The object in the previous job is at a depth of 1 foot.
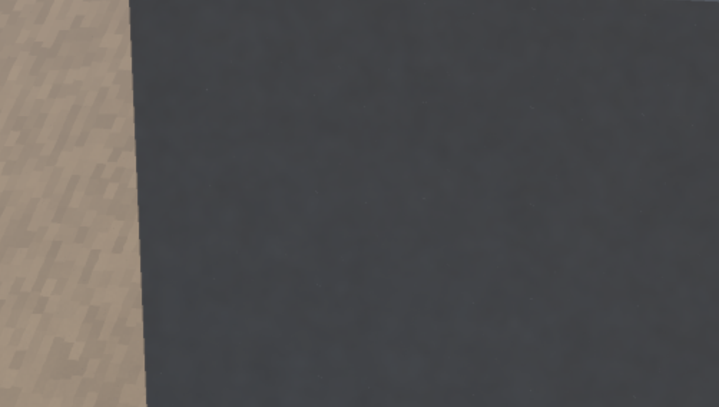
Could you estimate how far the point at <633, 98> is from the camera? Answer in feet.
about 13.6 feet

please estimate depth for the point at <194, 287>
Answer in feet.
about 14.2 feet

